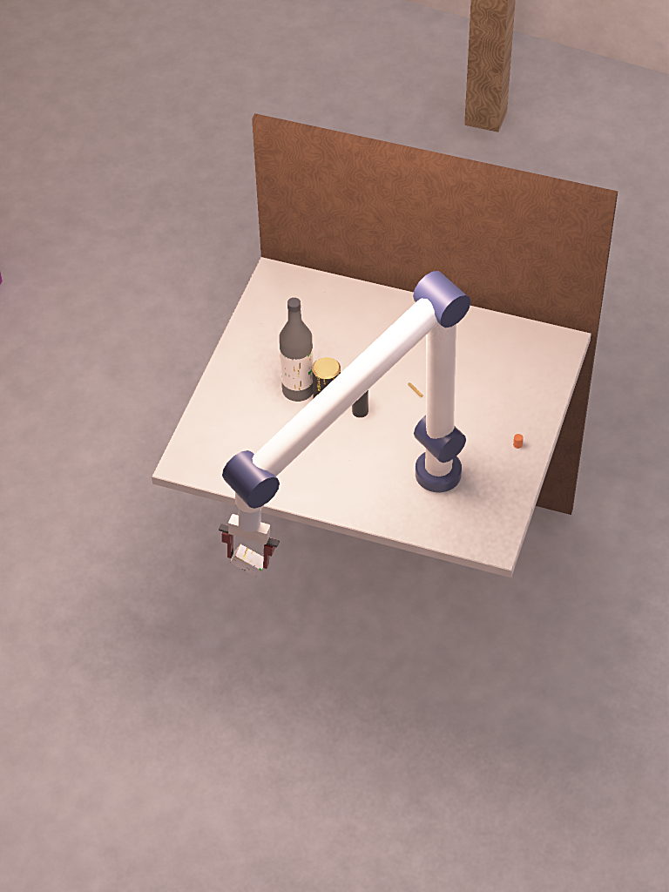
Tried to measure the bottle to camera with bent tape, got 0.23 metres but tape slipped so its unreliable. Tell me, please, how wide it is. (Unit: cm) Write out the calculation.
Distance ≈ 424.7 cm
Edges: (280, 349), (312, 348)
Size in pixels = √((312 − 280)² + (349 − 348)²) = 32 px
Focal length ≈ 1860 px
Real size = distance × size in pixels ÷ focal length = 424.7 × 32 ÷ 1860 = 7.3 cm
